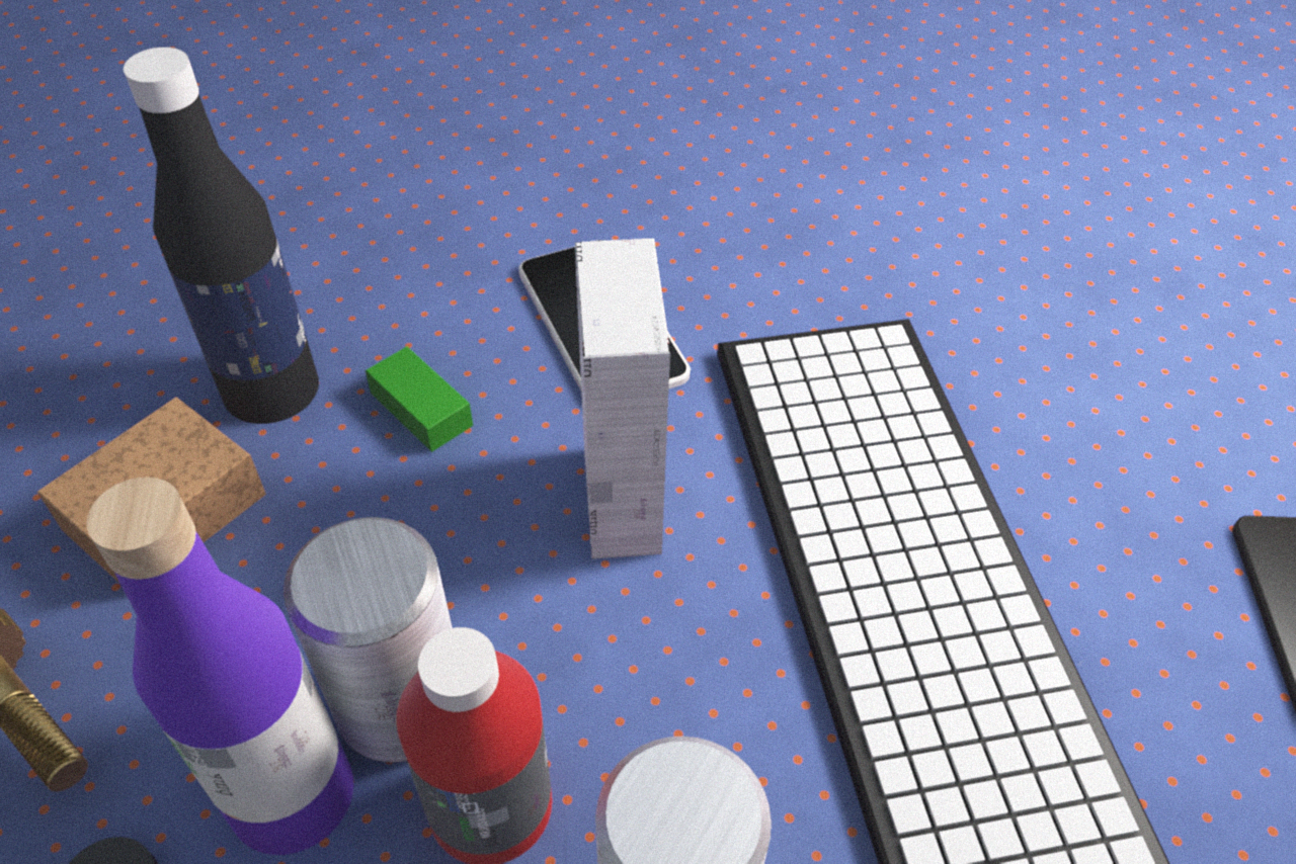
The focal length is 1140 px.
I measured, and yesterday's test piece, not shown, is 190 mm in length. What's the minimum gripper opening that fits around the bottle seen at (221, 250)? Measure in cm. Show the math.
Depth ~ 61.3 cm
Edges: (163, 255), (268, 213)
Apparent size = sqrt((268 - 163)**2 + (255 - 213)**2) = 113 px
True size = depth * apparent size / focal length = 61.3 * 113 / 1140 = 6.1 cm
